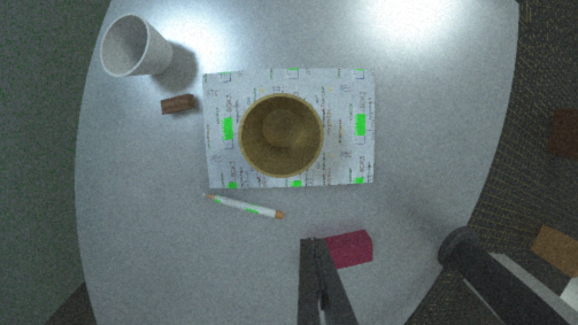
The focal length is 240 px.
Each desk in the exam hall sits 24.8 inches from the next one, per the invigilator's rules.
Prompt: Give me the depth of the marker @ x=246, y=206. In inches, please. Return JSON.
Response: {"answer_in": 12.8}

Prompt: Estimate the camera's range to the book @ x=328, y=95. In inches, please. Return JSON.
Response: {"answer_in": 11.1}

